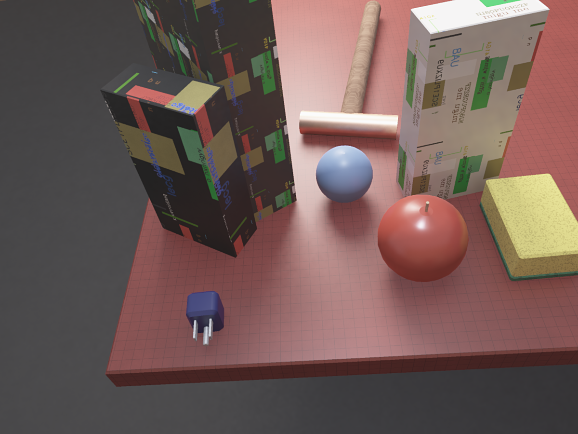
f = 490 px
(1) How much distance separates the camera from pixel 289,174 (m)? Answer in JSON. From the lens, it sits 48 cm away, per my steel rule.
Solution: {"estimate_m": 0.48}
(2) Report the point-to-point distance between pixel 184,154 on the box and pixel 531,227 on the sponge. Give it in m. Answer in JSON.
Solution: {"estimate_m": 0.293}
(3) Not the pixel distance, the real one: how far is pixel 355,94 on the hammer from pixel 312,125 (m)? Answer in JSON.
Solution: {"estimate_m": 0.068}
